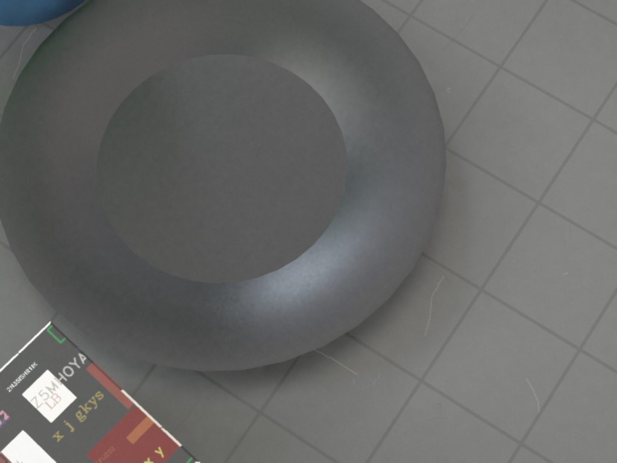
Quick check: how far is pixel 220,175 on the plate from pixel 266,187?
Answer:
approx. 2 cm
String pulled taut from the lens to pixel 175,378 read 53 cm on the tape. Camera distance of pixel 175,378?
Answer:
53 cm
